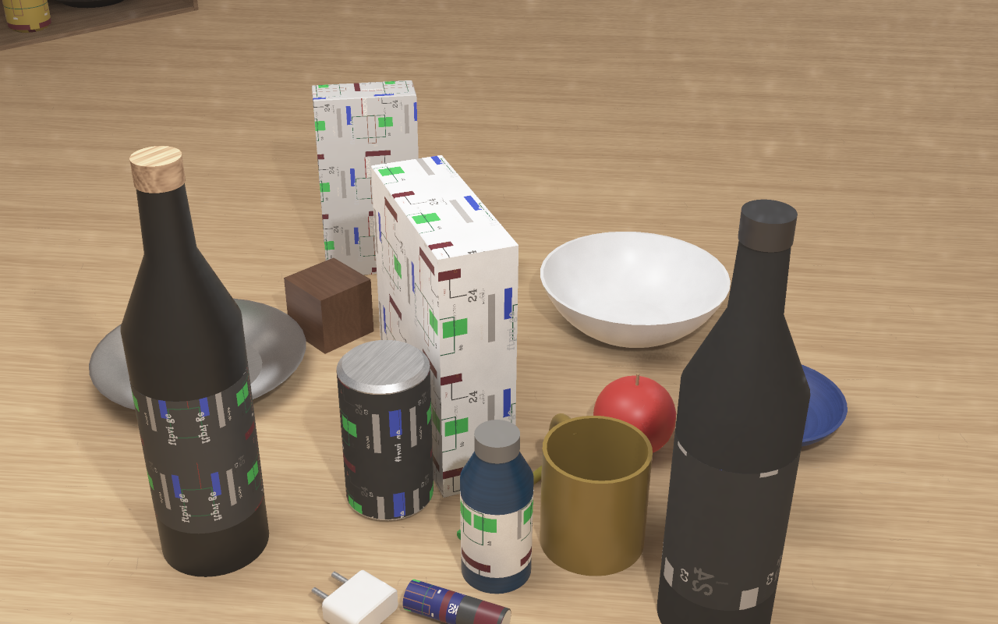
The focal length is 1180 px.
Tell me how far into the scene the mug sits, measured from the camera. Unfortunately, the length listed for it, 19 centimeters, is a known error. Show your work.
True size ≈ 11.2 cm
Opposite edges: (588, 574), (600, 416)
Size in the image = √((600 - 588)² + (574 - 416)²) = 158 px
Distance from the camera = focal length × true size / size in the image = 1180 × 11.2 / 158 = 83.6 cm
